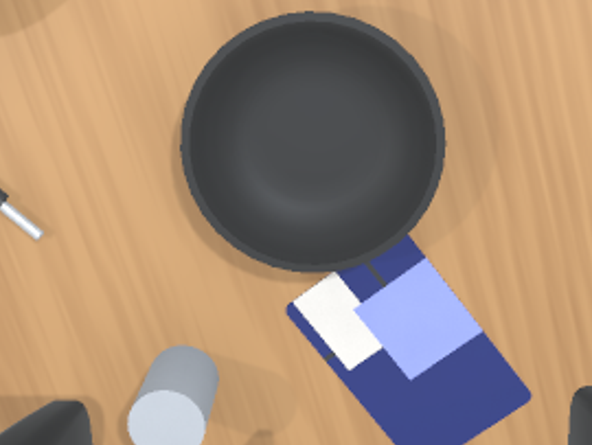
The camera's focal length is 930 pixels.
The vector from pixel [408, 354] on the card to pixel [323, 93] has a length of 103 mm.
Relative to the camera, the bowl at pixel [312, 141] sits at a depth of 325 mm.
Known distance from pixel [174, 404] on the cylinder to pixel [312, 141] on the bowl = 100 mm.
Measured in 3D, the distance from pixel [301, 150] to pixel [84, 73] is 79 mm.
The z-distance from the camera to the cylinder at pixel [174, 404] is 312 mm.
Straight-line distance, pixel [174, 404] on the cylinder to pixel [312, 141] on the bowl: 100 mm.
